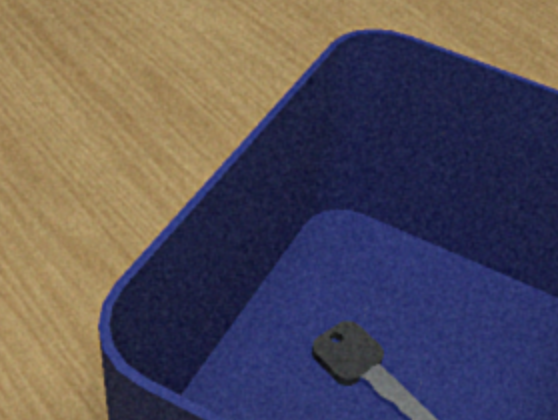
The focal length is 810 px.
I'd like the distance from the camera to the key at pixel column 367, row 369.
Approximately 9.5 inches
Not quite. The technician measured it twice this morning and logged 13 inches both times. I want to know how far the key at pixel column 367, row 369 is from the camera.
13 inches
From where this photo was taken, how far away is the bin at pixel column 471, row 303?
Approximately 14.5 inches
